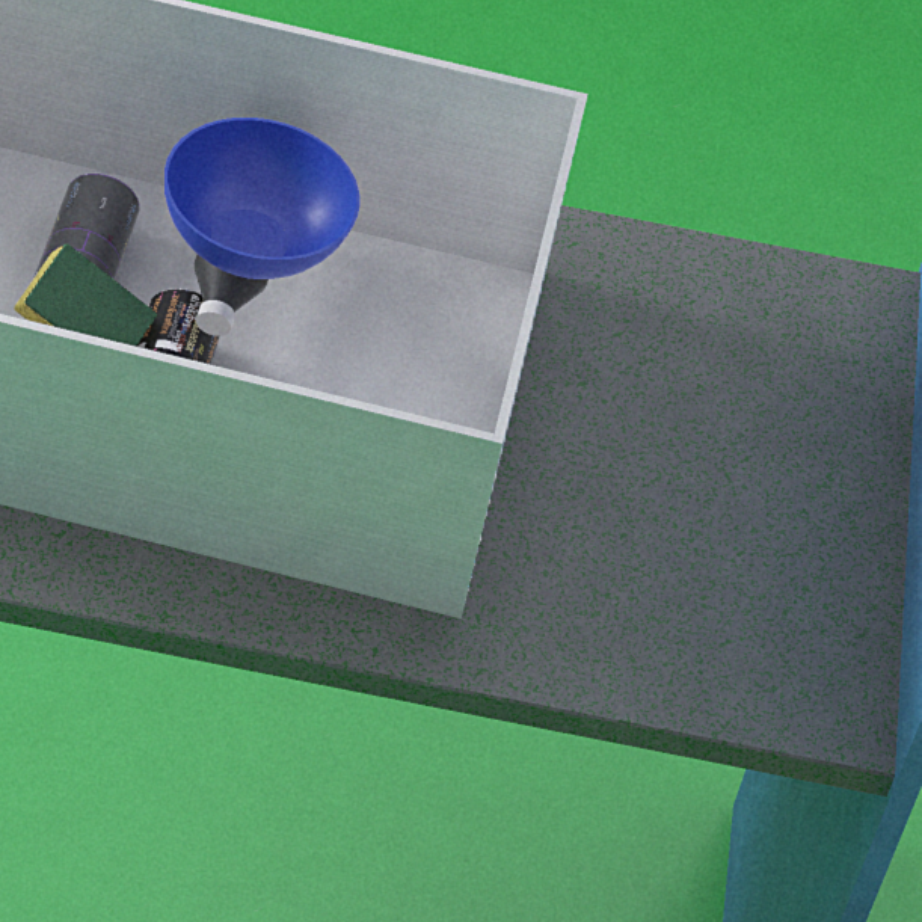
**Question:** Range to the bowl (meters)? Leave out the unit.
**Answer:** 3.03

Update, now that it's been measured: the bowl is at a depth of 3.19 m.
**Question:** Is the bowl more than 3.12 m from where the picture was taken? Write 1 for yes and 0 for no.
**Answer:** 1

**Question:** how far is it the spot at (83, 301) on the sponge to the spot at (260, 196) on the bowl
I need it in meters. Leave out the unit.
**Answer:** 0.19

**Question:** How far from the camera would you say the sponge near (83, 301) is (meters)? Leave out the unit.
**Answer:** 3.13

